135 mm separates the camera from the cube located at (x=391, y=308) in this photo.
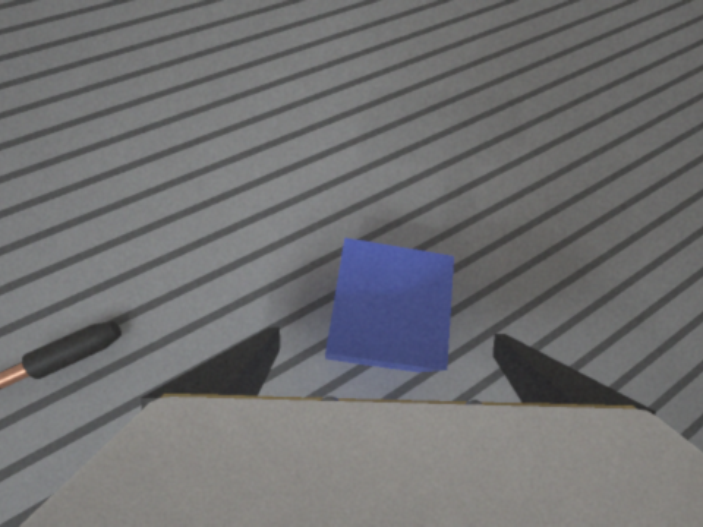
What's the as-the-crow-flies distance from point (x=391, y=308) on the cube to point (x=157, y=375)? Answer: 111 mm
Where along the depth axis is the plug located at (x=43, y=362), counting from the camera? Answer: 153 mm
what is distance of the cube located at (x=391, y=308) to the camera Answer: 135 mm
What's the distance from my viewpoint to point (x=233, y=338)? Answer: 172 mm
